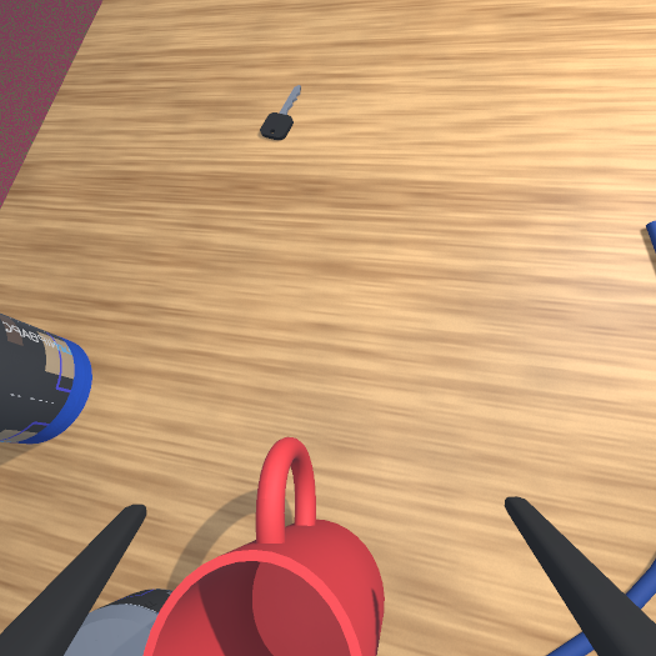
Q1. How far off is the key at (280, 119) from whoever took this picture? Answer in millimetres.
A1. 299

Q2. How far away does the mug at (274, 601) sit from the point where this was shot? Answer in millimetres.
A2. 195

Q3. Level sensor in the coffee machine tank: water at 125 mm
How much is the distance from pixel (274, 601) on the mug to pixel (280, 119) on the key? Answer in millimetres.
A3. 302

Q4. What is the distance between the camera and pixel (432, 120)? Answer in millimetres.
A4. 277

